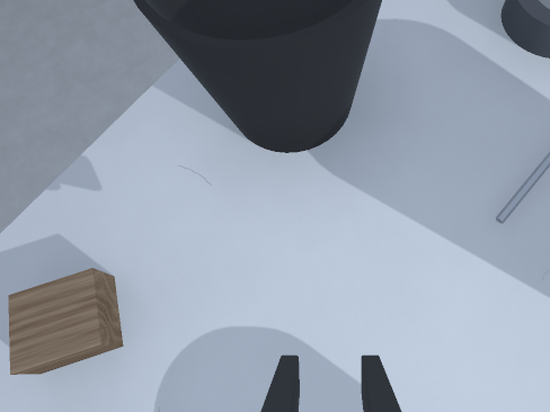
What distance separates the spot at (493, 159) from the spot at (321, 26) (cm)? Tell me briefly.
11.1 cm or so.
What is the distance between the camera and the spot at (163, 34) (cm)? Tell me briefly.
12.5 cm, roughly.
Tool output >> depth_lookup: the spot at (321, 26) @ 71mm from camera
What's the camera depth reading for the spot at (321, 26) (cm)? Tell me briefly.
7.1 cm, as you mentioned.
